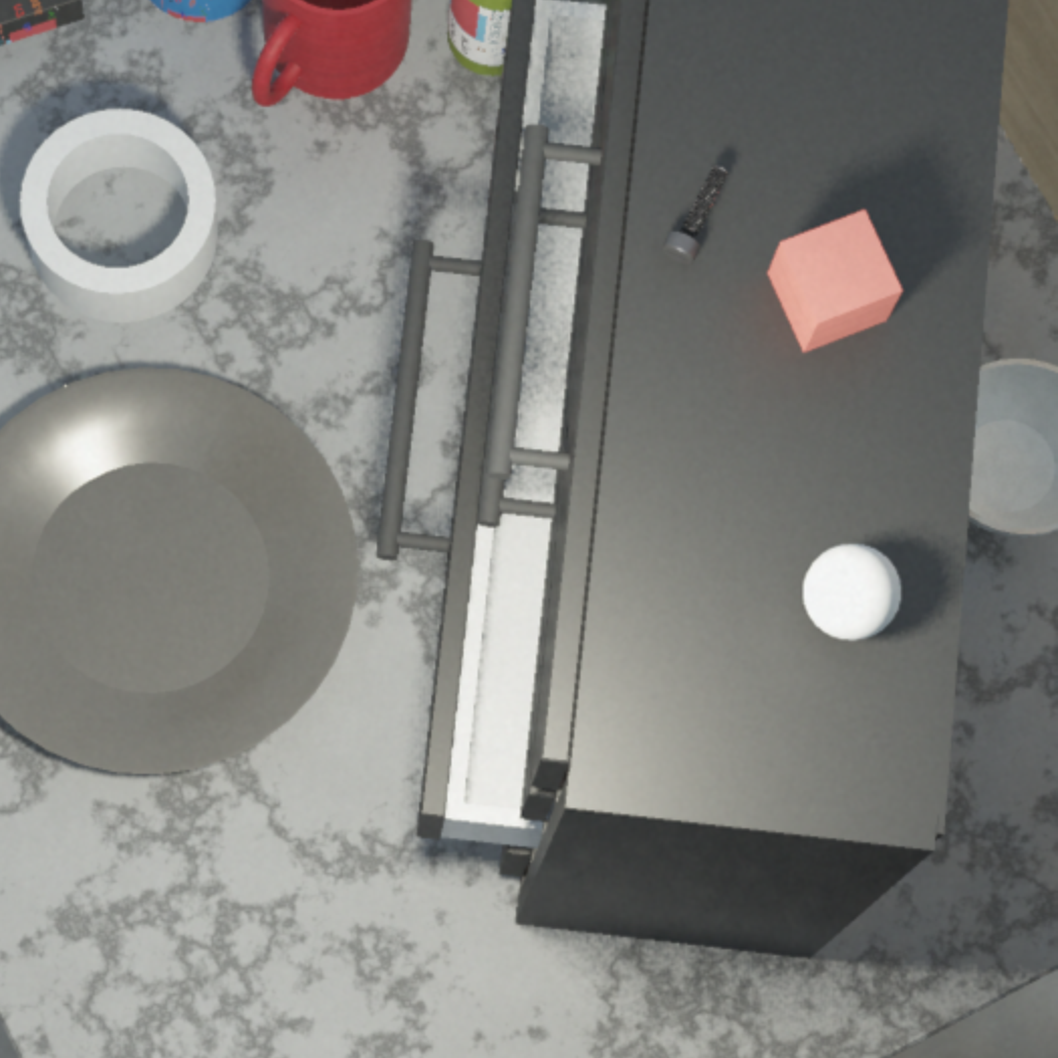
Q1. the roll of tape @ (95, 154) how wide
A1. ~0.1 m

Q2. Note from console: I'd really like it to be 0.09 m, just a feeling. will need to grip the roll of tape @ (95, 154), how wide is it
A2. ~0.1 m

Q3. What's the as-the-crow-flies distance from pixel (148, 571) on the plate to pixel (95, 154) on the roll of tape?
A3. ~0.23 m

